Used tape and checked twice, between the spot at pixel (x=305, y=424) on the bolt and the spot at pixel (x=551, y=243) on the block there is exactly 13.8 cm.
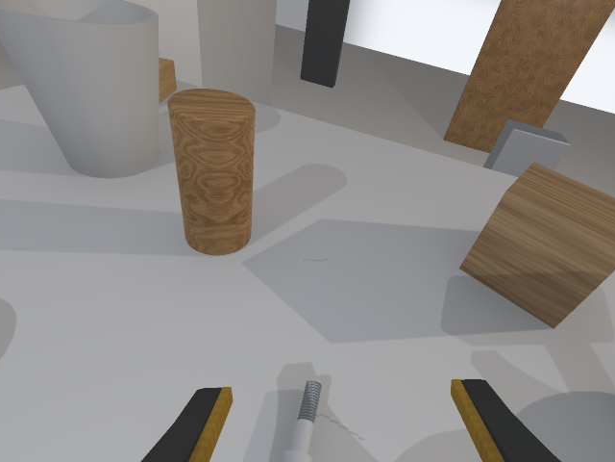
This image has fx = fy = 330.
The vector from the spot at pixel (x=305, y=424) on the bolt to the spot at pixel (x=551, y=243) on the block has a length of 13.8 cm.
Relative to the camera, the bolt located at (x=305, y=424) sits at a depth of 11.1 cm.
